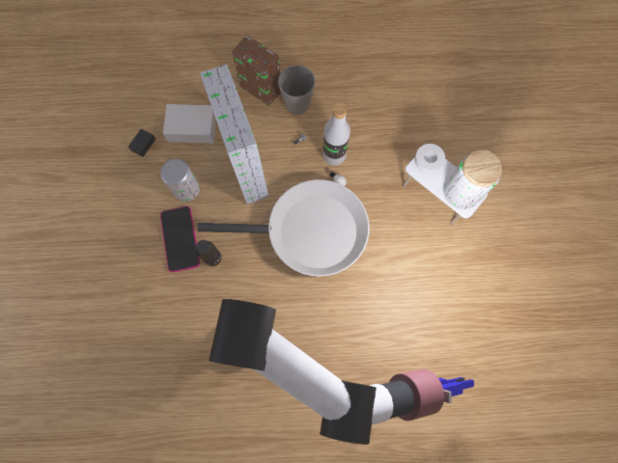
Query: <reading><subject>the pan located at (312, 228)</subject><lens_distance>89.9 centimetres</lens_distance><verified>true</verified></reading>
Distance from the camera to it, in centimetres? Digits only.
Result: 89.9
